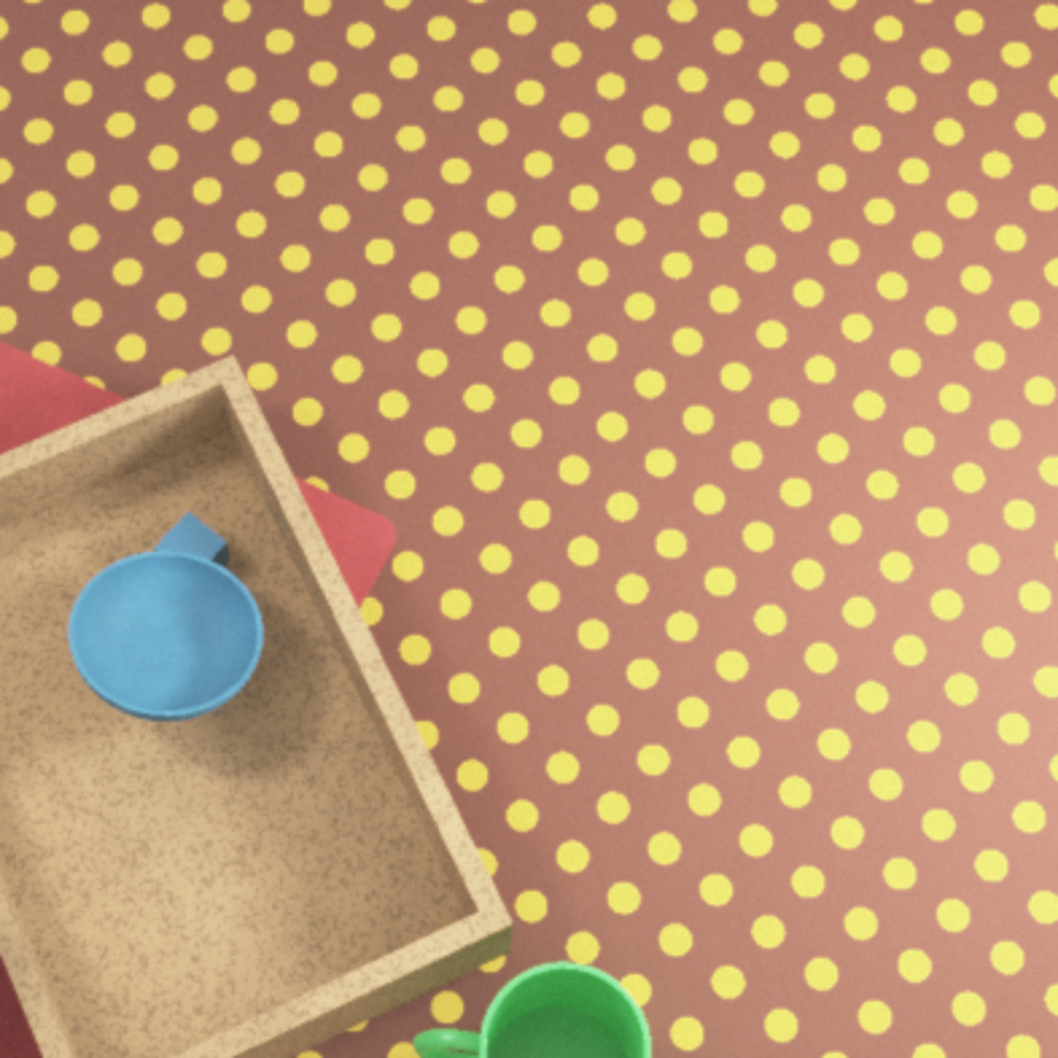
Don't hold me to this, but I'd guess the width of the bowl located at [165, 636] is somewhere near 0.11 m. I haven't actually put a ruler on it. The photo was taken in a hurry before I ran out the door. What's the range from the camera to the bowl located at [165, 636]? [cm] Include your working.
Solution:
Real span ≈ 11.1 cm
Opposite edges: (71, 636), (262, 636)
Span in pixels = 262 - 71 = 191 px
Focal length ≈ 2670 px
Depth = focal length · real span / span in pixels = 2670 · 11.1 / 191 = 155.2 cm
